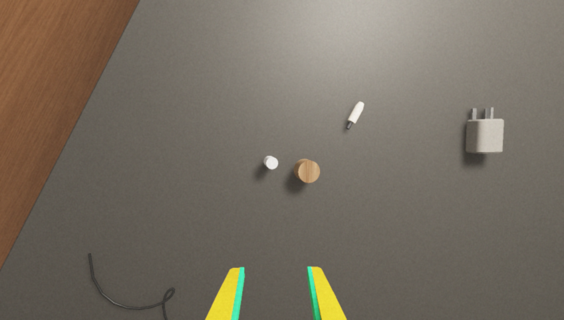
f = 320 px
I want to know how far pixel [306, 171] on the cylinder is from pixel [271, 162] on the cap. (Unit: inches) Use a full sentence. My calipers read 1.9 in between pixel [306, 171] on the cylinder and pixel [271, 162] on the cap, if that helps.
The 3D distance between pixel [306, 171] on the cylinder and pixel [271, 162] on the cap comes to 1.9 in.
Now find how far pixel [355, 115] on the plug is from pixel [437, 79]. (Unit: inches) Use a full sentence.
Measured in 3D, the distance from pixel [355, 115] on the plug to pixel [437, 79] is 5.6 in.
